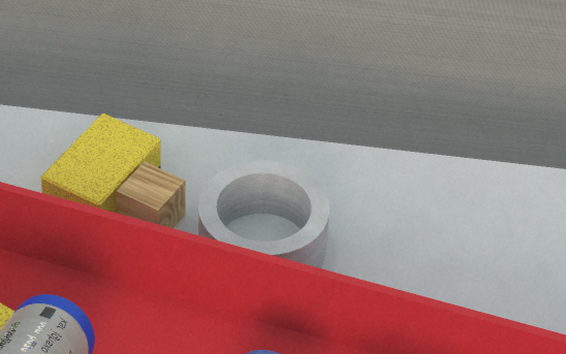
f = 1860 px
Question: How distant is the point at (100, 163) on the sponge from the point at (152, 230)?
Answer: It's about 0.12 m.

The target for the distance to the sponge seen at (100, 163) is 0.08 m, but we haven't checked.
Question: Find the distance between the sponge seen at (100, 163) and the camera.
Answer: Around 1.53 m.

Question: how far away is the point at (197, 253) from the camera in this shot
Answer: Somewhere near 1.43 m.

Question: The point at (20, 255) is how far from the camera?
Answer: The depth is 1.5 m.

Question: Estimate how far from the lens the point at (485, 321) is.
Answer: Roughly 1.37 m.

